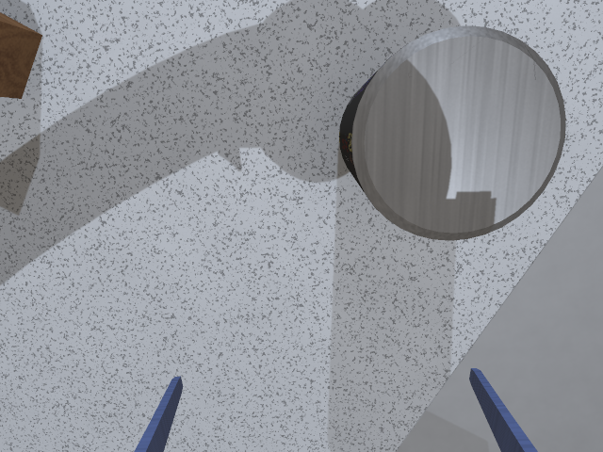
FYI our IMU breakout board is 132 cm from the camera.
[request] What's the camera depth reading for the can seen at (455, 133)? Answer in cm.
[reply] 13.5 cm
